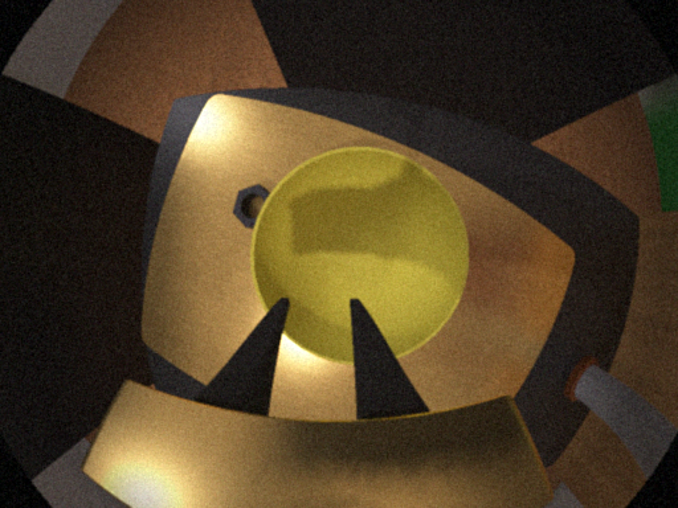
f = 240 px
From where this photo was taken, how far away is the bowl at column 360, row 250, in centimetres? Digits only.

23

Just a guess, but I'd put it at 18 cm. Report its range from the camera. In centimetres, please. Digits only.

23

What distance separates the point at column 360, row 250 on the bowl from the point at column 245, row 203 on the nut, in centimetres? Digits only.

12.5

